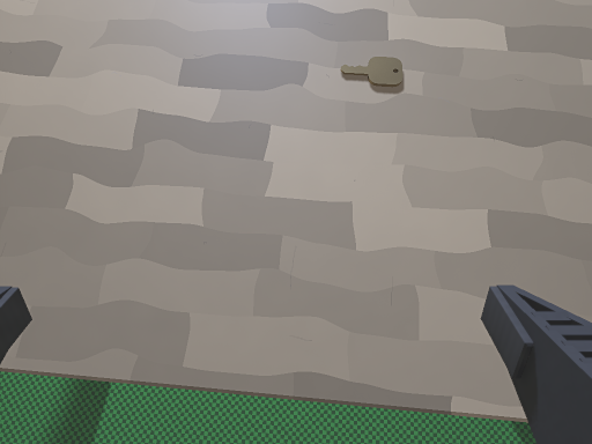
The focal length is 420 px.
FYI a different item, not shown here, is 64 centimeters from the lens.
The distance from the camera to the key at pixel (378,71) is 32.5 centimeters.
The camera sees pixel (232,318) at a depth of 25.8 centimeters.
